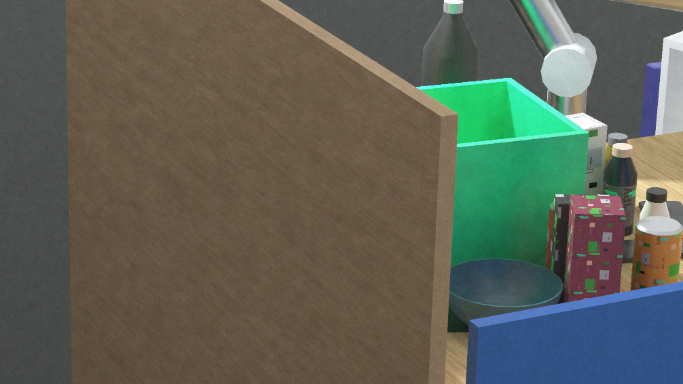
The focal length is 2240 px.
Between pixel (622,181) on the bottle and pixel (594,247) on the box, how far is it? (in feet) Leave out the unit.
1.3
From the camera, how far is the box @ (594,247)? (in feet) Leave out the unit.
9.9
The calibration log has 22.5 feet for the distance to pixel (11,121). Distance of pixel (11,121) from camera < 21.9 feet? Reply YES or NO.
NO
